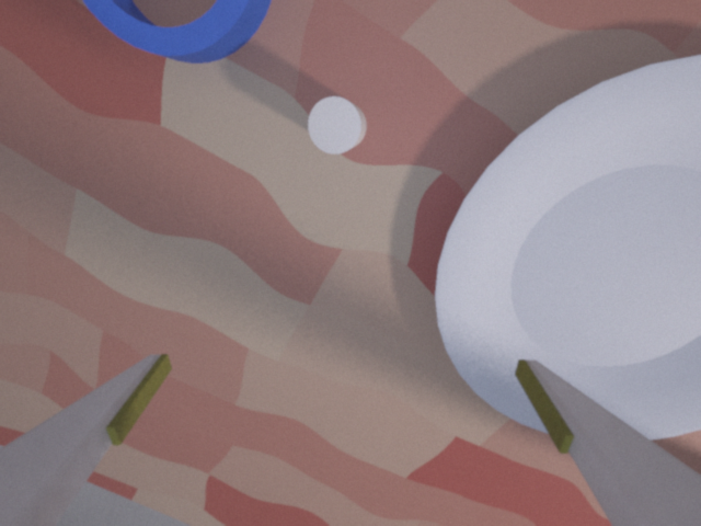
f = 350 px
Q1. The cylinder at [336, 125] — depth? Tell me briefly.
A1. The distance between the lens and the cylinder at [336, 125] is 16.3cm.

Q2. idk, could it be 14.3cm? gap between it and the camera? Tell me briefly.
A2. Along the camera's viewing axis, the cylinder at [336, 125] is 16.3cm out.

